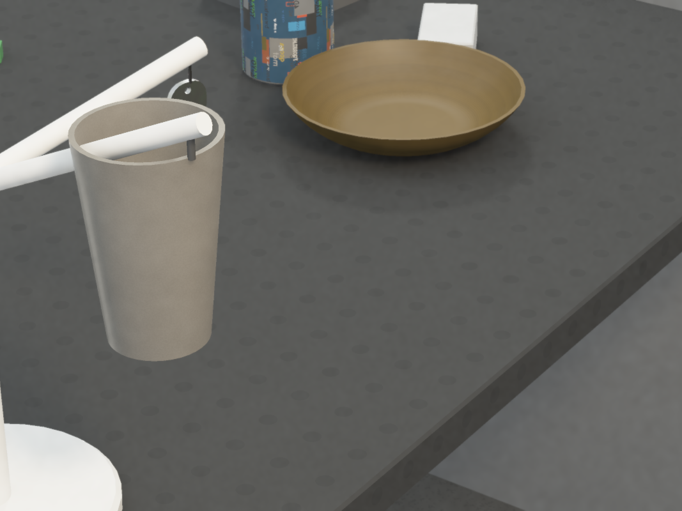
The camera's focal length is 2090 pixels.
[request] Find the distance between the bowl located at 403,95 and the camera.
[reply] ~64.1 inches.
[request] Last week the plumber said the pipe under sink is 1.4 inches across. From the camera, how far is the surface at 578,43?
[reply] ~68 inches.
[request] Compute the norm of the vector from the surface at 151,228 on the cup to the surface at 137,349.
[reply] ~2.8 inches.
